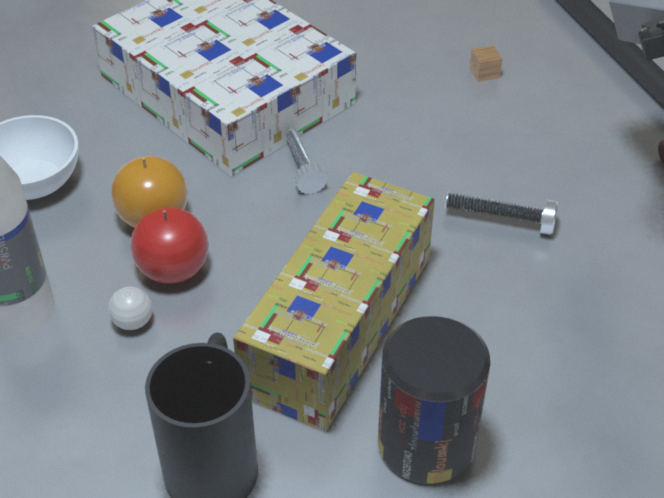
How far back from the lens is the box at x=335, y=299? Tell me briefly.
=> 814 millimeters from the camera.
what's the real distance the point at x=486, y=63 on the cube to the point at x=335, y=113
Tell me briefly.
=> I'd say 166 millimeters.
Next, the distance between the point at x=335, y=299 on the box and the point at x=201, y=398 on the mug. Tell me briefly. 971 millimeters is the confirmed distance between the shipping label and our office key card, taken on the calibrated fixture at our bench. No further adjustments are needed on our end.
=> My estimate is 124 millimeters.
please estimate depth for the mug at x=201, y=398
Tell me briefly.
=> Estimated at 781 millimeters.
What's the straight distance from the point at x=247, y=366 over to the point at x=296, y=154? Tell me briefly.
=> Around 276 millimeters.
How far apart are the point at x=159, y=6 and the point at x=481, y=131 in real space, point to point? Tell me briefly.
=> 354 millimeters
